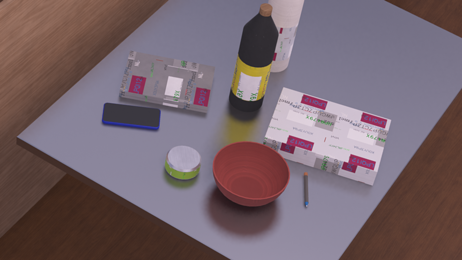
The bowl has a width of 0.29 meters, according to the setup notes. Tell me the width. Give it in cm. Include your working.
Real span ≈ 29.0 cm, as given
Answer: 29.0 cm
